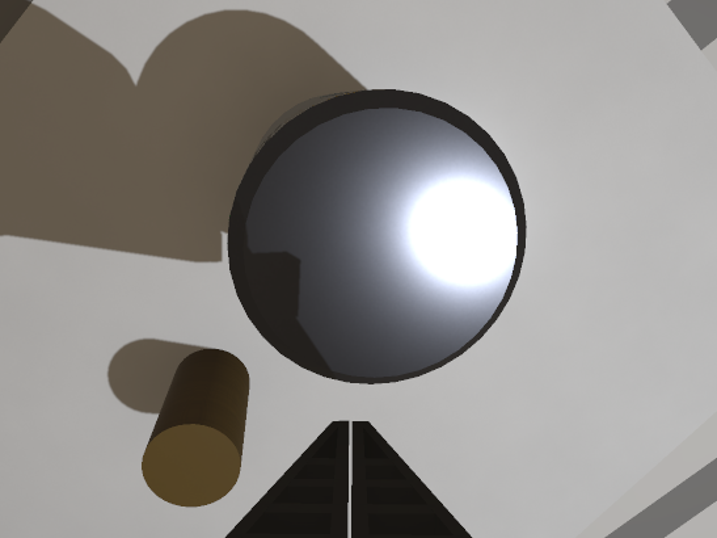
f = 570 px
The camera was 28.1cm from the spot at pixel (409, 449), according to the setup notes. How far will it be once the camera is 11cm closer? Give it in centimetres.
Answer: 17.1cm
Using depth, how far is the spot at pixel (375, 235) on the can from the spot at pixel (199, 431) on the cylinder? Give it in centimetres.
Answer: ~10.6cm
